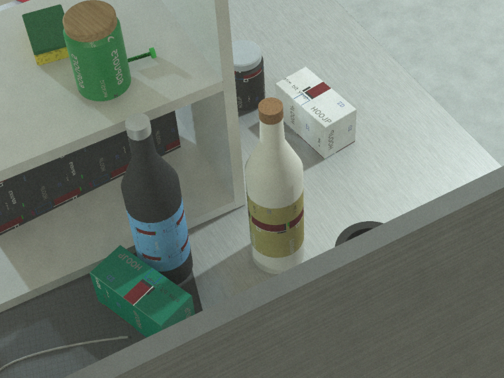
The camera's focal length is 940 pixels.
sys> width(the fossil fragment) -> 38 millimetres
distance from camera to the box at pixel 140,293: 1245 millimetres
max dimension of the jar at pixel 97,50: 128 millimetres
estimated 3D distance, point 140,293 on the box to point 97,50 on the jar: 330 millimetres
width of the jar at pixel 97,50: 69 millimetres
